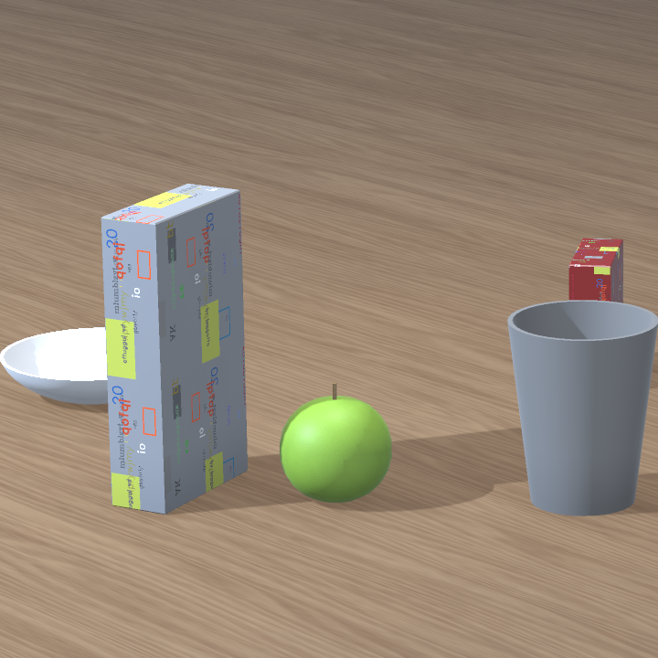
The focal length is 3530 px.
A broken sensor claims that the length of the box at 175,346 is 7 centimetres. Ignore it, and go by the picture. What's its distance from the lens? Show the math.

Actual size: about 19.2 cm
Endpoints: (170, 190), (179, 507)
Apparent size = sqrt((179 - 170)^2 + (507 - 190)^2) = 317 px
Depth = focal length * actual size / apparent size = 3530 * 19.2 / 317 = 213.8 cm
